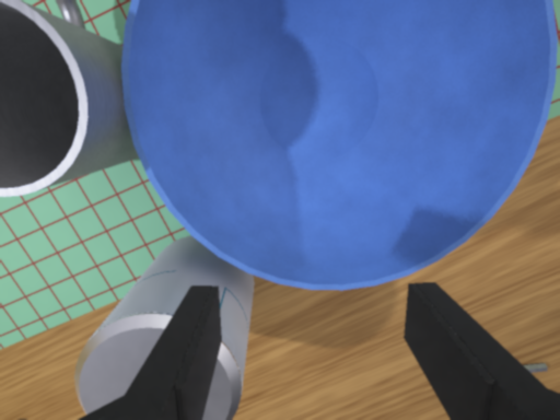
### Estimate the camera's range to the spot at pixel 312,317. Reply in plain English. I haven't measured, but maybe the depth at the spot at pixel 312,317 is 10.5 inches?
Around 10.8 inches.

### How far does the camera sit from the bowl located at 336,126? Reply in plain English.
The camera is 9.1 inches from the bowl located at 336,126.

